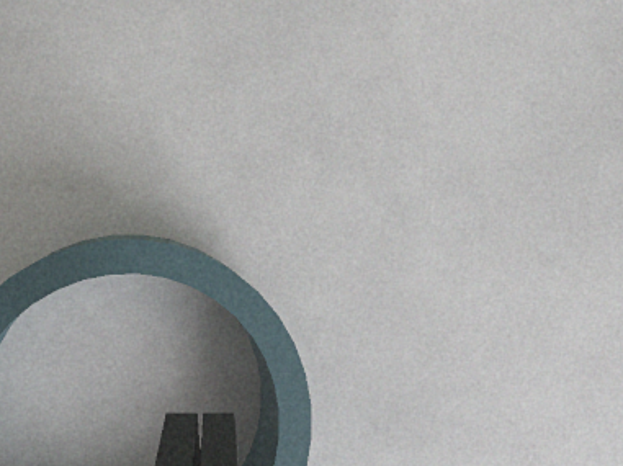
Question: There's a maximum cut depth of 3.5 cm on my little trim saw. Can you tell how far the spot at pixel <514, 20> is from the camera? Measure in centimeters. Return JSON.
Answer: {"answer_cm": 20.3}

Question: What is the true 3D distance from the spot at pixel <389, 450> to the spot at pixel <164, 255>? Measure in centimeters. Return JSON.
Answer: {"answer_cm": 9.4}

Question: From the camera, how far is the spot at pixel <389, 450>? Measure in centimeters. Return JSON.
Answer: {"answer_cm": 19.8}

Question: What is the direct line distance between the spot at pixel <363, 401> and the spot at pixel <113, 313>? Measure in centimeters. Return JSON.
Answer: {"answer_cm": 7.8}

